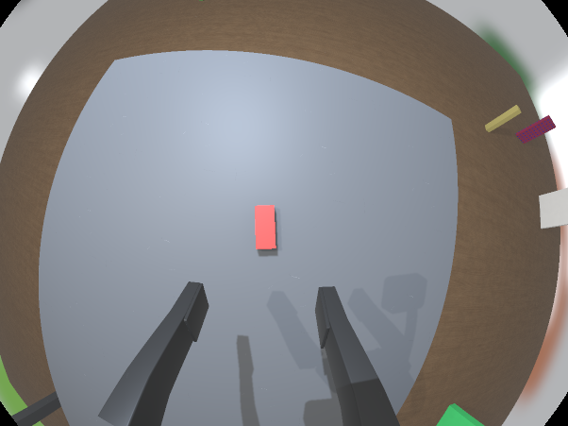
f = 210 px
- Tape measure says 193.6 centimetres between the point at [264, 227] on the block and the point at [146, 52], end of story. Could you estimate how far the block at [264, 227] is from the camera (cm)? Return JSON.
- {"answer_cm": 20.8}
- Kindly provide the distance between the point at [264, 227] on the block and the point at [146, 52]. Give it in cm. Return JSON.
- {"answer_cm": 193.6}
